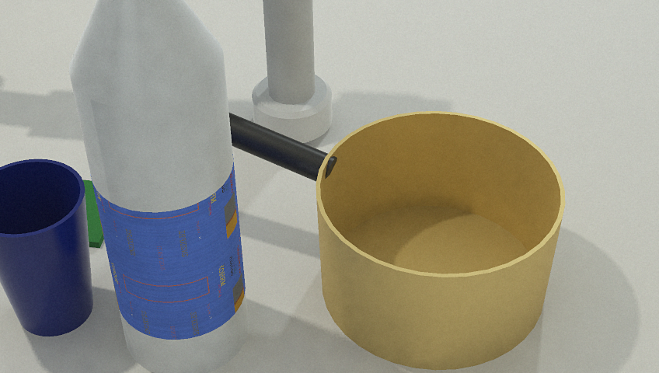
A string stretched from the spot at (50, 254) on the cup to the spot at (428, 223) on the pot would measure 0.295 m.
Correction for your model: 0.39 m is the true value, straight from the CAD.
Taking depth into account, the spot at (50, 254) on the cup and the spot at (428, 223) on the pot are 0.39 m apart.
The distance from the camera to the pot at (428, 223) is 1.119 m.
